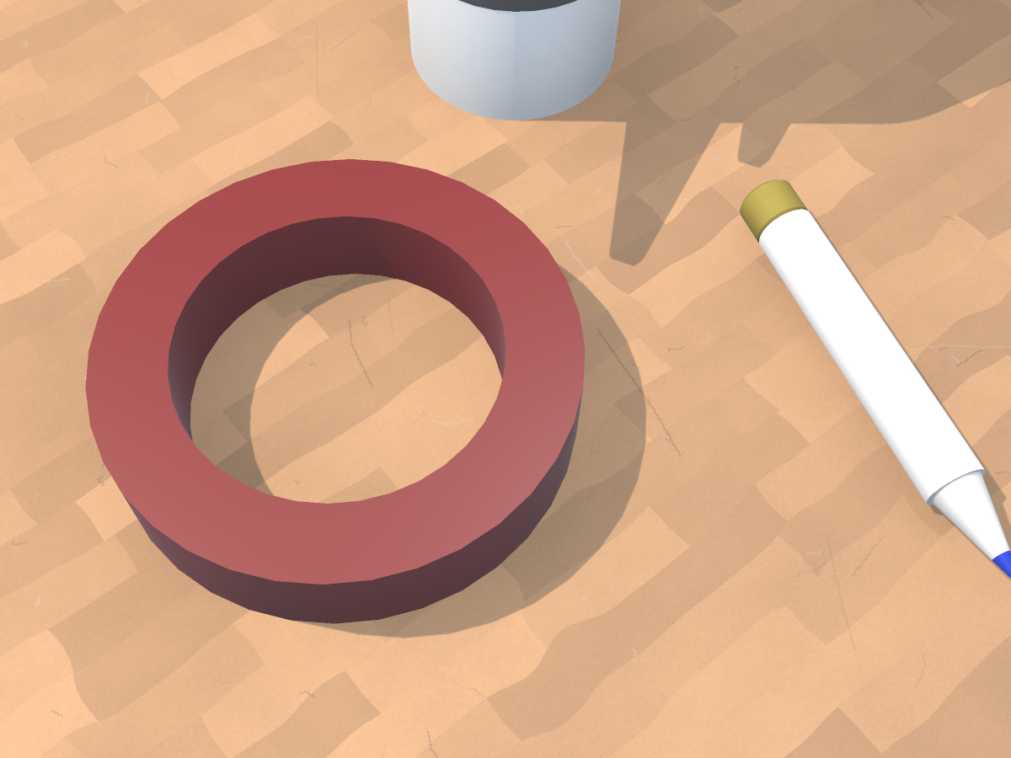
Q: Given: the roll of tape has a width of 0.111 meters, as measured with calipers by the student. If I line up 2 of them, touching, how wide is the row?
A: That comes to 0.222 meters.
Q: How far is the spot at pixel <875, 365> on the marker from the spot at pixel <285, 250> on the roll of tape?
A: The spot at pixel <875, 365> on the marker and the spot at pixel <285, 250> on the roll of tape are 0.145 meters apart.
